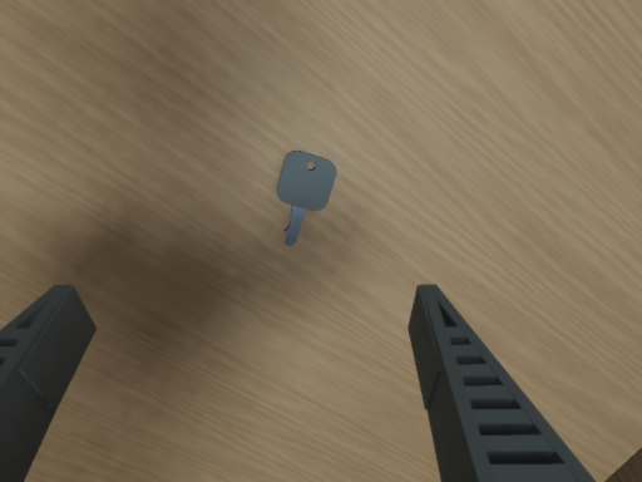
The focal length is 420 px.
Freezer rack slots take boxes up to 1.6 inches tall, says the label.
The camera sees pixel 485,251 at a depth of 8.8 inches.
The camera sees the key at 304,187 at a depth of 7.8 inches.
